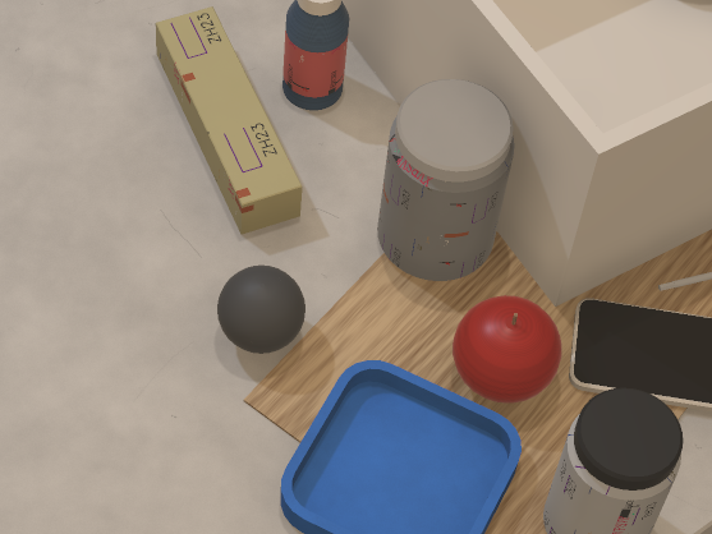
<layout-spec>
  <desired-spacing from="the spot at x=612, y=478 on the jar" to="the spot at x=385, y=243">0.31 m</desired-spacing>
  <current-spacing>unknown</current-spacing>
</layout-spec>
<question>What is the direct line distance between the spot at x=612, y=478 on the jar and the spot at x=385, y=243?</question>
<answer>Approx. 0.268 m</answer>
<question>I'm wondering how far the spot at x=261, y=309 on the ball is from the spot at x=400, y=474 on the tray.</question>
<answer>Approx. 0.135 m</answer>
